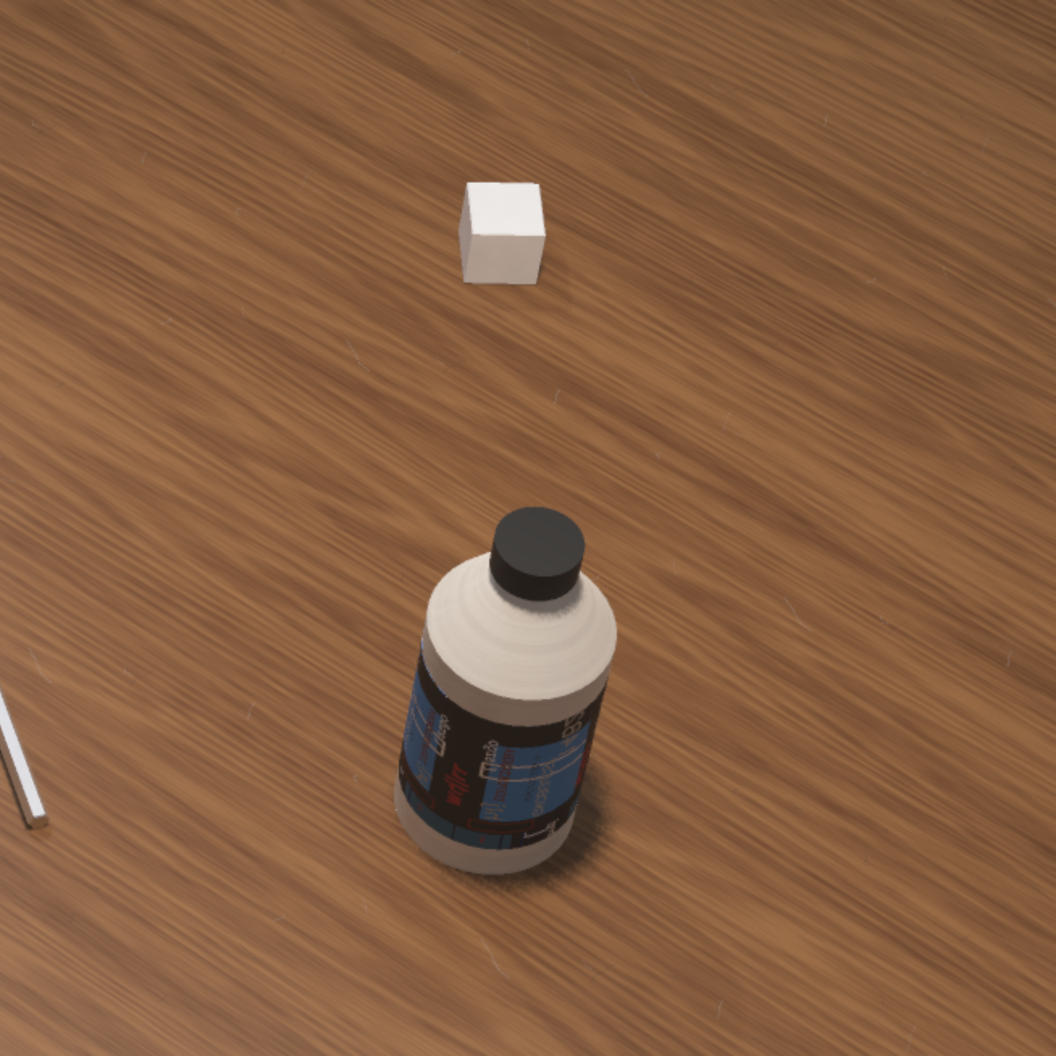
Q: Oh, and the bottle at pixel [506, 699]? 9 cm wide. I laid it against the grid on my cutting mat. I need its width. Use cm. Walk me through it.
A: Real span = 9.0 cm (given)
No estimate is needed, so the answer is 9.0 cm.
